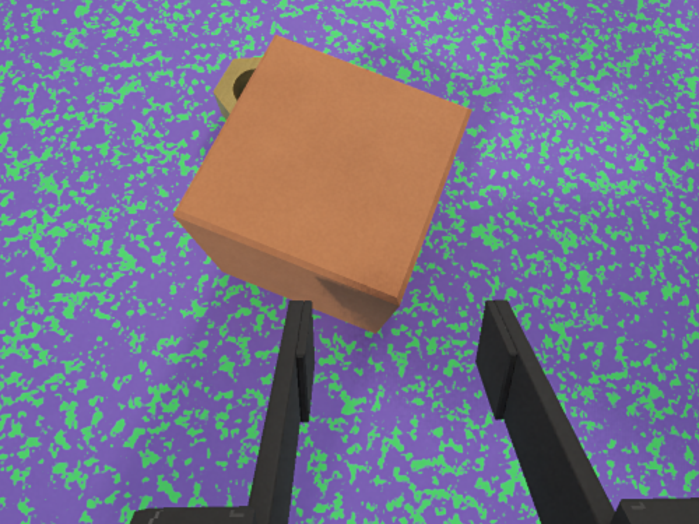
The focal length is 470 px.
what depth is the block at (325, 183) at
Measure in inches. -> 4.2
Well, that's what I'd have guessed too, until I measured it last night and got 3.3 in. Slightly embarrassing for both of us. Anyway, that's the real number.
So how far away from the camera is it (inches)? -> 3.3
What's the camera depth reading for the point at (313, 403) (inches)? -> 4.5
